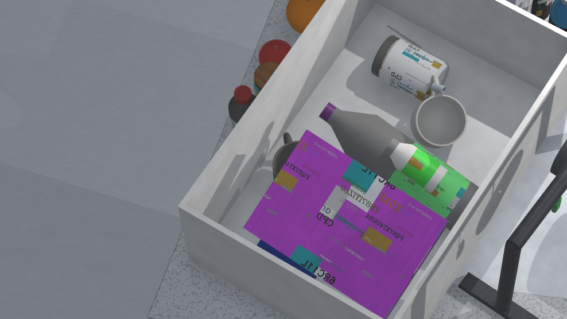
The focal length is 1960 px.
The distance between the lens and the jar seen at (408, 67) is 3.36 m.
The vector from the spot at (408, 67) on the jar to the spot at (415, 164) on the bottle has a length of 0.24 m.
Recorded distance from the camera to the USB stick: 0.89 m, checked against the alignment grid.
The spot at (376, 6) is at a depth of 3.51 m.
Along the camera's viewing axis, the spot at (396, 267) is 3.16 m out.
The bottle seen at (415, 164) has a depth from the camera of 3.19 m.
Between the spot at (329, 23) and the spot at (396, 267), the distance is 0.45 m.
